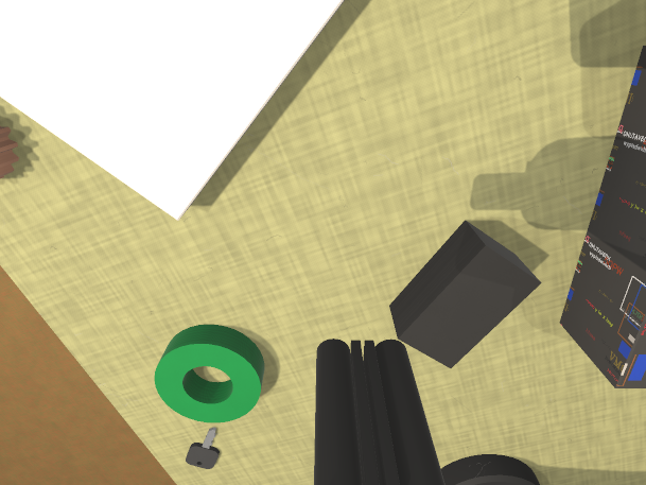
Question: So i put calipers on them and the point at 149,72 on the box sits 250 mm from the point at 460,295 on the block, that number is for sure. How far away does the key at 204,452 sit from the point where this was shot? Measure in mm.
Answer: 426 mm

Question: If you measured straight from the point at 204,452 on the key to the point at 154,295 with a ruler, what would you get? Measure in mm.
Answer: 193 mm

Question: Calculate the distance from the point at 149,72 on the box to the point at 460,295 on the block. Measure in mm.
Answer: 250 mm

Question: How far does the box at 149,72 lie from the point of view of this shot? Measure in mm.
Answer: 242 mm

